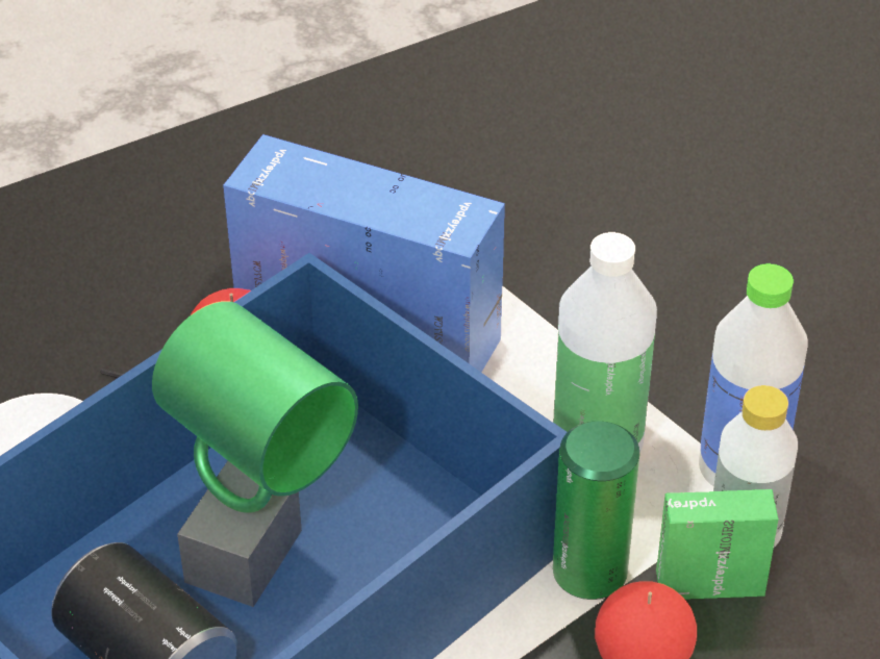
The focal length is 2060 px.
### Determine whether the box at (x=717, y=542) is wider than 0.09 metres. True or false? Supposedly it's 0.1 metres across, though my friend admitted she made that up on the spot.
false

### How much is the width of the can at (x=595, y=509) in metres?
0.05

